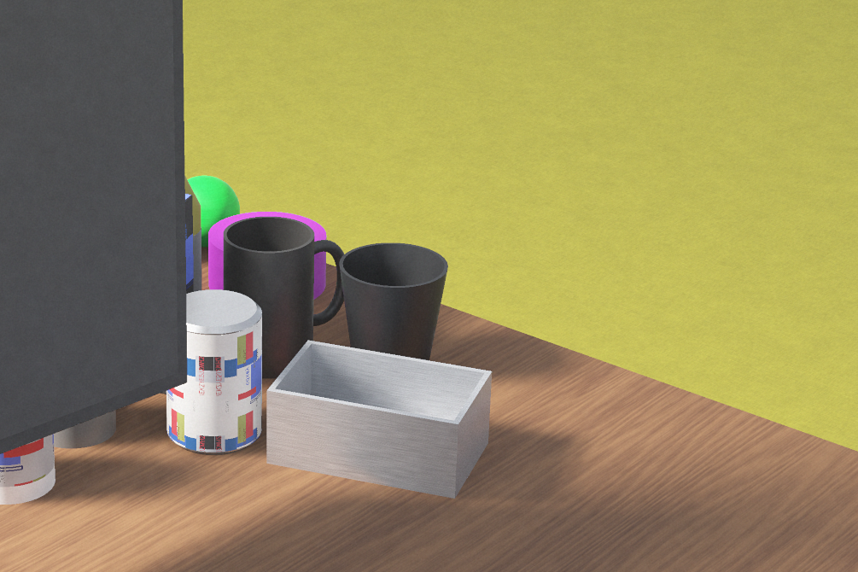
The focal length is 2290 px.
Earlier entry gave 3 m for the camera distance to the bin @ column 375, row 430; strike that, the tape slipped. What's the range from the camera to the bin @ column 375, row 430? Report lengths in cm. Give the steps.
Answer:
Real size: about 17.4 cm
Opposite edges: (267, 400), (488, 437)
Size in pixels = sqrt((488 - 267)^2 + (437 - 400)^2) = 224 px
Distance = focal length * real size / size in pixels = 2290 * 17.4 / 224 = 177.9 cm
